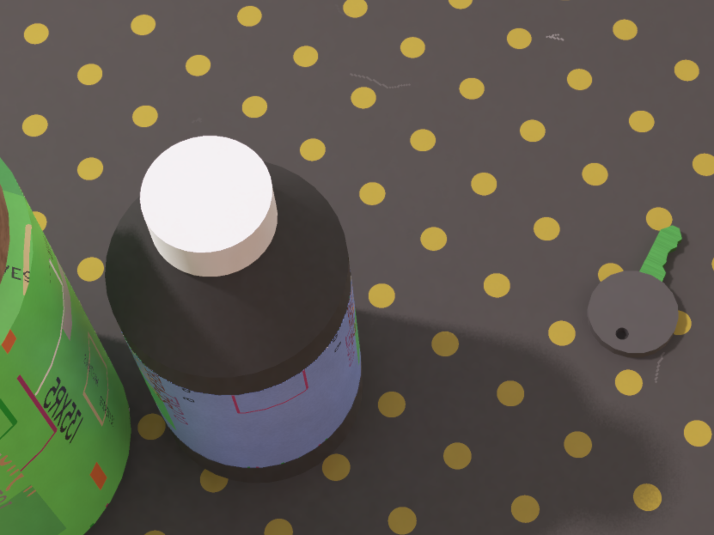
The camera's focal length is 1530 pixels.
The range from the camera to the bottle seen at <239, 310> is 36 cm.
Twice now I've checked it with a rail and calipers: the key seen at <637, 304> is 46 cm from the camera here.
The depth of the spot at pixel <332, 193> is 49 cm.
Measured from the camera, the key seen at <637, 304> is 46 cm away.
